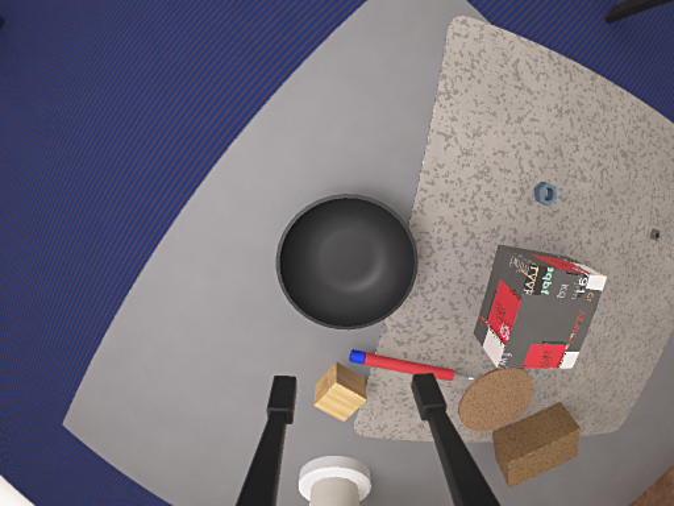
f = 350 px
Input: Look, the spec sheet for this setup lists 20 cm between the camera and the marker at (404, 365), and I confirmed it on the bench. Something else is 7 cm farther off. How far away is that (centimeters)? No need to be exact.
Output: 27 cm.
